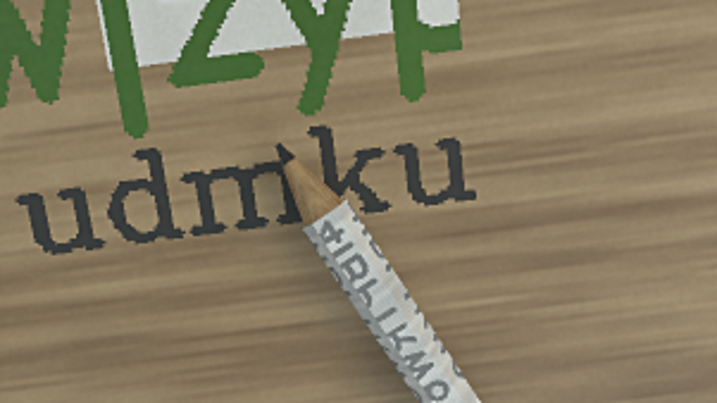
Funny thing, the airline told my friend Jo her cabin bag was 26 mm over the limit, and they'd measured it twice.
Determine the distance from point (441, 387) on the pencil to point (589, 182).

Approx. 52 mm

